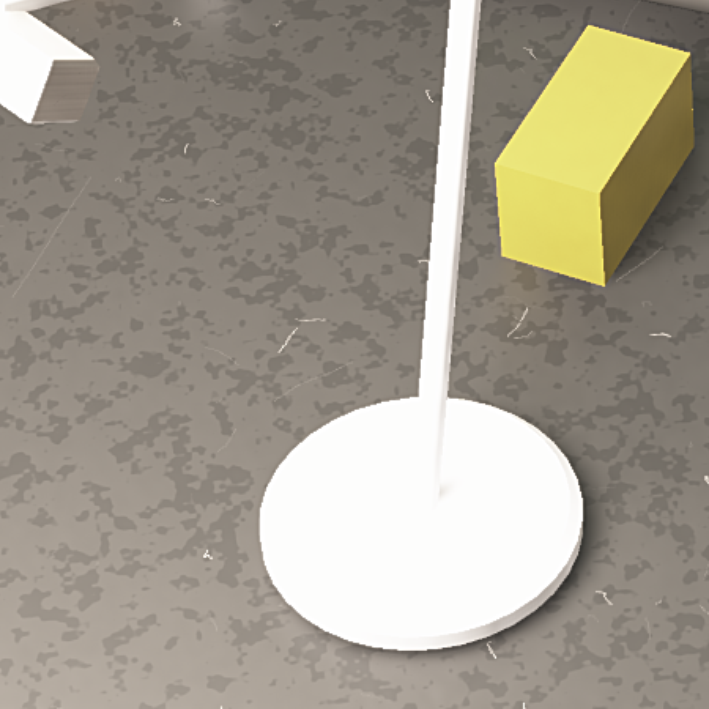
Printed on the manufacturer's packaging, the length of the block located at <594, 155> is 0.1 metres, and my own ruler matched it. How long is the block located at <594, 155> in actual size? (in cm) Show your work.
Real size ≈ 10.0 cm (from the question)
So the length is 10.0 cm.
